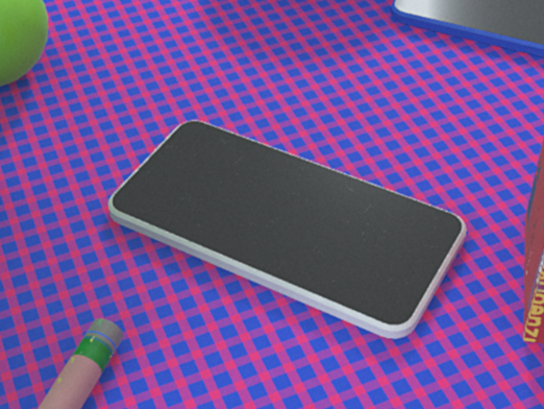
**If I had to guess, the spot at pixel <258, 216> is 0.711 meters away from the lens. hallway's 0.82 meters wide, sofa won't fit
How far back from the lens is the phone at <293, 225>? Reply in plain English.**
The camera is 0.444 meters from the phone at <293, 225>.

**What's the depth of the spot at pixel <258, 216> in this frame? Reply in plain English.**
Somewhere near 0.449 meters.

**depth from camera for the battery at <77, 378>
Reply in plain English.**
It's about 0.382 meters away.

